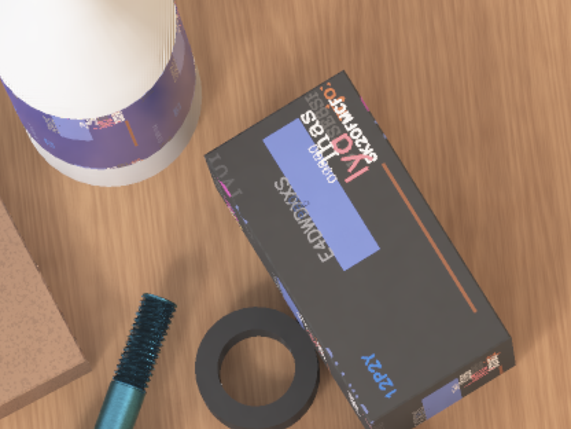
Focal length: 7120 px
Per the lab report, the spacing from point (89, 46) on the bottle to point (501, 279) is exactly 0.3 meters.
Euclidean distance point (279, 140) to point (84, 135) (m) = 0.1
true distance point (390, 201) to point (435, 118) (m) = 0.1
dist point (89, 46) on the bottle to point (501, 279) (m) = 0.3
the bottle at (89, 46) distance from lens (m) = 3
